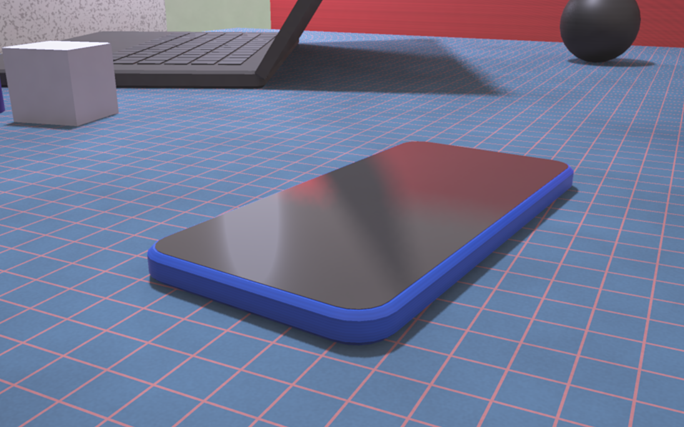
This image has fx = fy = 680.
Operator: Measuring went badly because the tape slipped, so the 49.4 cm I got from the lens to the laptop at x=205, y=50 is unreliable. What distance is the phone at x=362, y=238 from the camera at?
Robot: 17.7 cm
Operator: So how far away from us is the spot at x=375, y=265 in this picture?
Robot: 16.1 cm
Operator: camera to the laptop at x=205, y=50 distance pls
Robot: 56.4 cm
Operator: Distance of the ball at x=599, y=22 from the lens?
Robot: 56.7 cm
